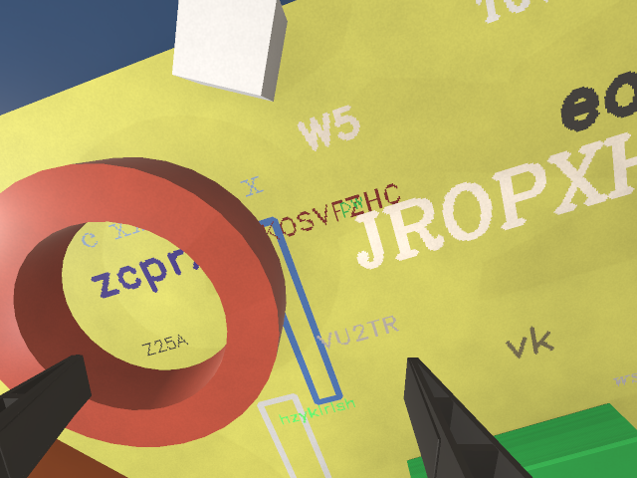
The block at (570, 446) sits 150 mm from the camera.
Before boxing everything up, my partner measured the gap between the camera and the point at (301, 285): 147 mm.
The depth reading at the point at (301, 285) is 147 mm.
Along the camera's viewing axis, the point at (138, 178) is 111 mm out.
